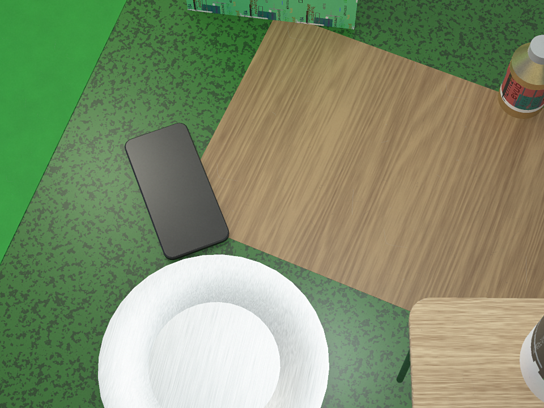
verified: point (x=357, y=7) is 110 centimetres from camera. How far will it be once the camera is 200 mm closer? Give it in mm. 900 mm
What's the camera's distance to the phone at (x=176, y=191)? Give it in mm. 1003 mm
